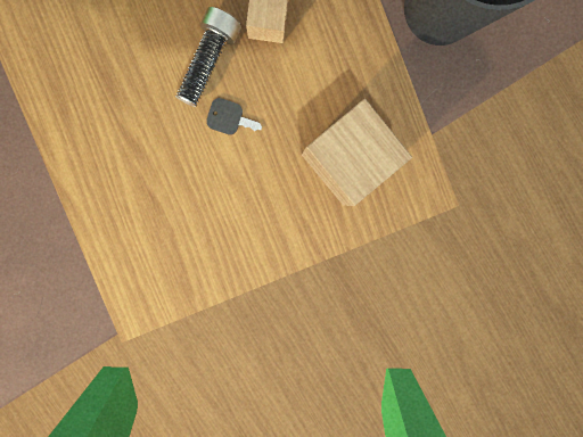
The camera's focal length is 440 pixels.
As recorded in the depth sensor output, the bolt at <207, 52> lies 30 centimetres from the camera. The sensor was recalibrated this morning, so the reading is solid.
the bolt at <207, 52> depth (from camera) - 30 centimetres
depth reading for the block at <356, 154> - 28 centimetres
